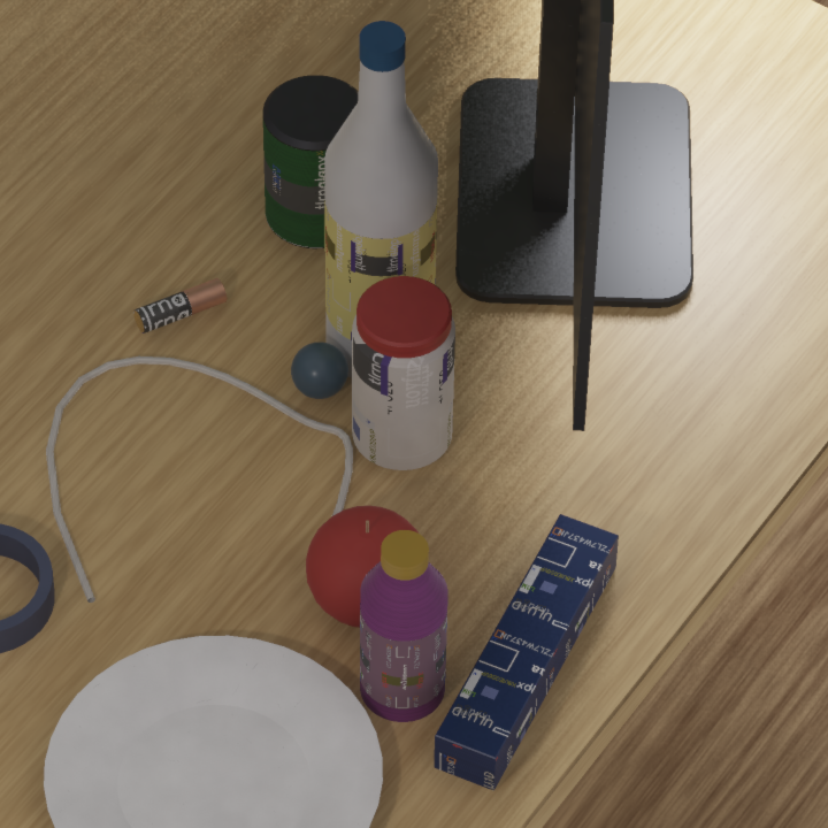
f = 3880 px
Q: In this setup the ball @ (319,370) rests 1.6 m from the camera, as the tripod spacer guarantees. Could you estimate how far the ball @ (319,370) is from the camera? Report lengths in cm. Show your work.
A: Depth = 160.0 cm (as stated)
No estimate is needed, so the answer is 160.0 cm.
